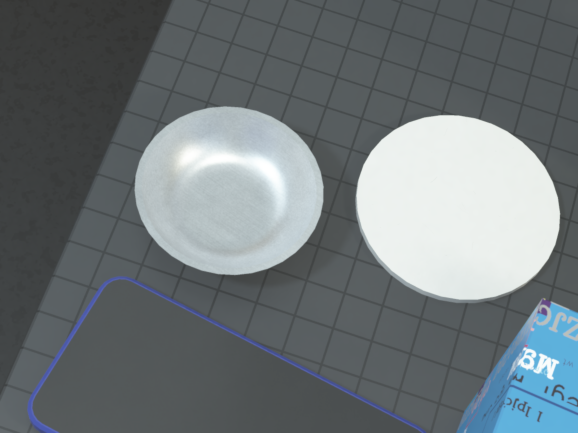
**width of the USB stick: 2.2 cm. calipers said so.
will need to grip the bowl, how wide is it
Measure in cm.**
8

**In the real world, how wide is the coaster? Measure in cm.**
9.2

